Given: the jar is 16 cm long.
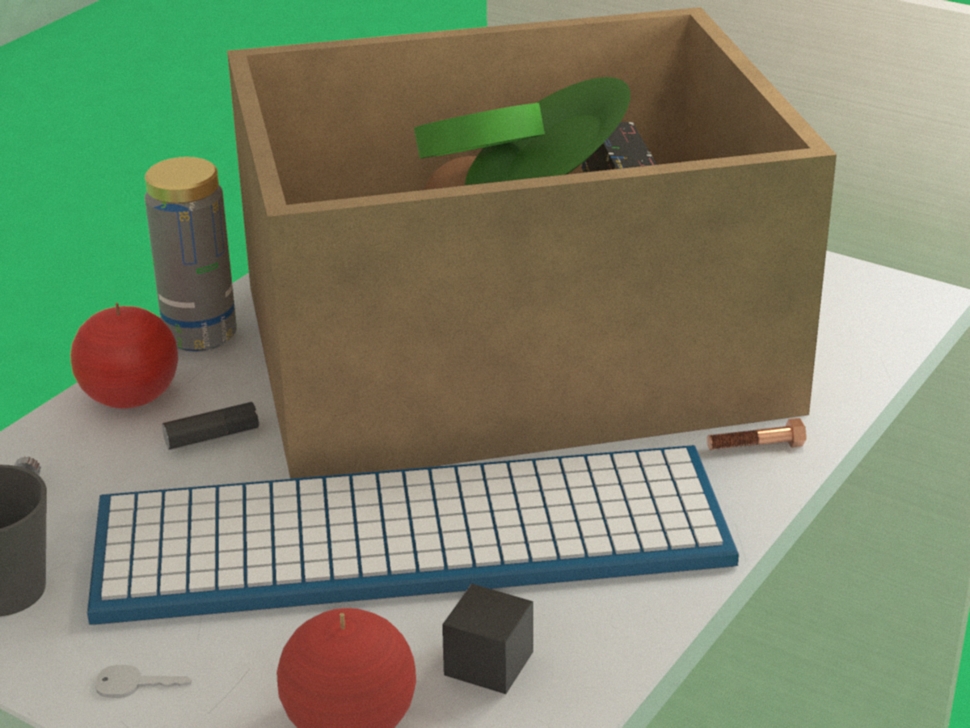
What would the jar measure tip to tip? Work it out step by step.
Actual size ≈ 16.0 cm, as given
So the length is 16.0 cm.
